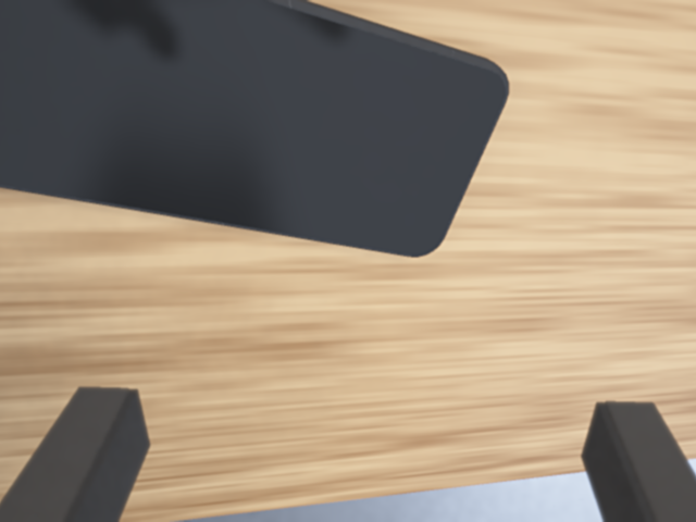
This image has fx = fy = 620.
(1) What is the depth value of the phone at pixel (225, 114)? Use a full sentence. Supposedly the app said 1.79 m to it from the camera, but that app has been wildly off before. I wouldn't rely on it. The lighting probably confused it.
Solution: The depth of the phone at pixel (225, 114) is 0.173 m.
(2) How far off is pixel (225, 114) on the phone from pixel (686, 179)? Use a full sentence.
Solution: Taking depth into account, pixel (225, 114) on the phone and pixel (686, 179) are 0.17 m apart.
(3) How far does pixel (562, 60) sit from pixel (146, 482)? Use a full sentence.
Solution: Measured in 3D, the distance from pixel (146, 482) to pixel (562, 60) is 0.226 m.
